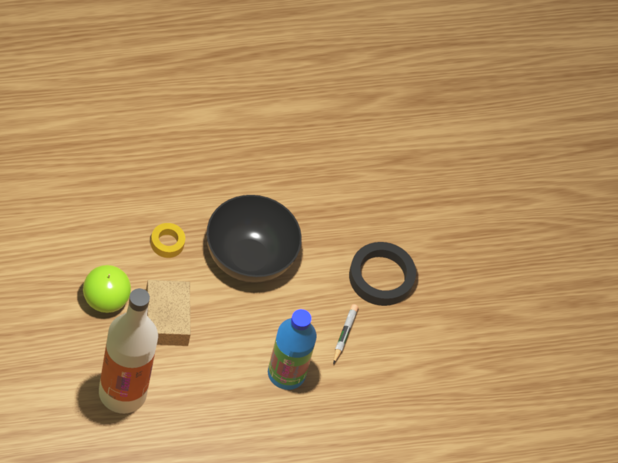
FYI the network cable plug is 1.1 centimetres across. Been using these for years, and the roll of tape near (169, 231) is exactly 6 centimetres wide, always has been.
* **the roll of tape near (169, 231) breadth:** 6 centimetres.
